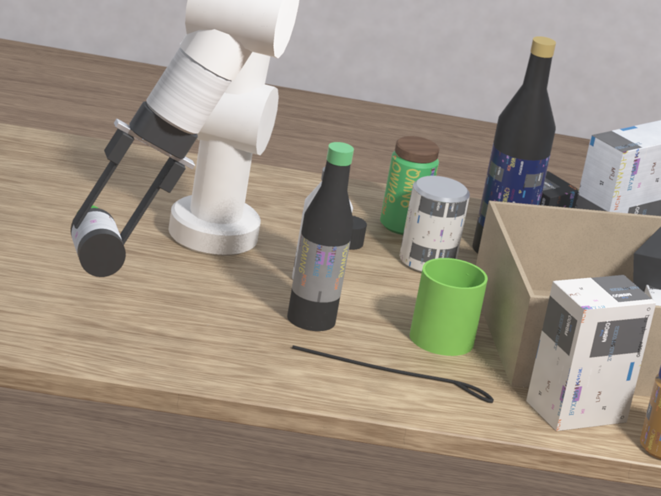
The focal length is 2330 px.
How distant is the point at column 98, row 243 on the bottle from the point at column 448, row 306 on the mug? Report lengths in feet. 1.8 feet
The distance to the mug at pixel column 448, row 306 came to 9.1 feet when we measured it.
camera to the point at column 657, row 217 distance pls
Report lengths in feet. 9.8 feet
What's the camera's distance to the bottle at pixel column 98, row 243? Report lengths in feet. 7.9 feet
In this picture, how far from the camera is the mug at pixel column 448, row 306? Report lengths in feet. 9.1 feet
